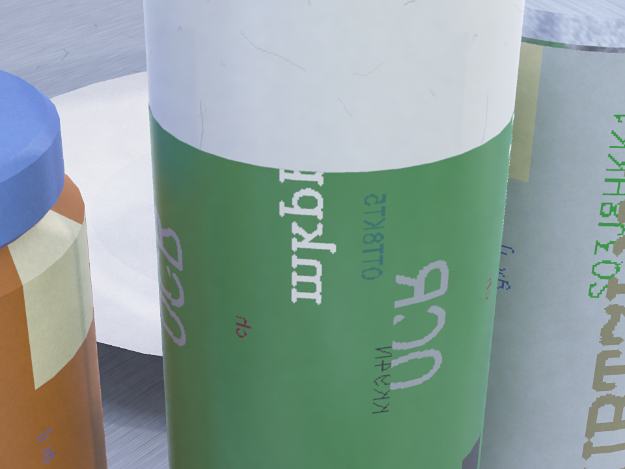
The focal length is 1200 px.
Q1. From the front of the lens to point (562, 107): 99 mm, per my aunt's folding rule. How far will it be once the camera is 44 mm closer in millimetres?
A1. 55 mm.

